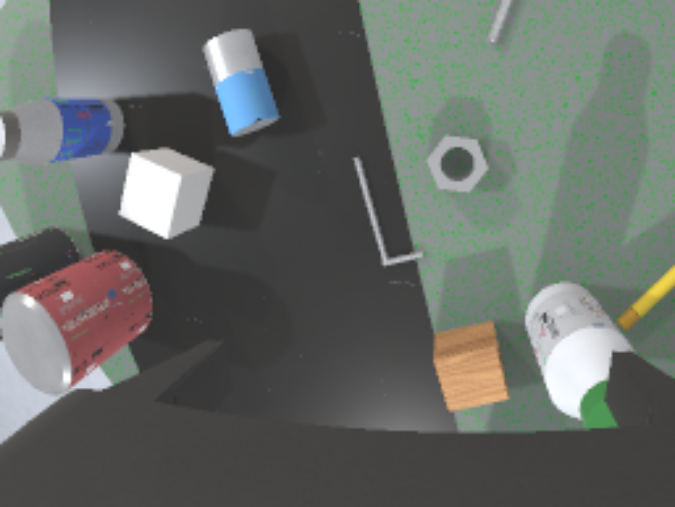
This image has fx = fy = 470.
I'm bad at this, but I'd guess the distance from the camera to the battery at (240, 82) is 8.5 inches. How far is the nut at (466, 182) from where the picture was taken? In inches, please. Approx. 10.4 inches
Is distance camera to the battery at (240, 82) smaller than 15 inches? Yes
